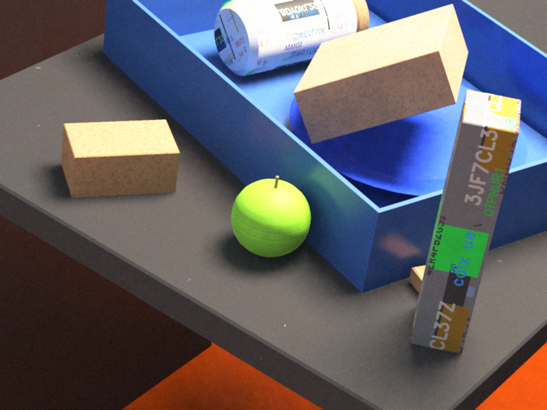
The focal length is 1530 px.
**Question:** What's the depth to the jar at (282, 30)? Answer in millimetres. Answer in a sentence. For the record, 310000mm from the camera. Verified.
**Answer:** I think there's been a mix-up: it looks like 1383mm, not 310000mm.

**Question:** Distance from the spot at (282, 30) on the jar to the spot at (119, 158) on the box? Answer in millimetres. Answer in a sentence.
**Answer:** I'd say 248mm.

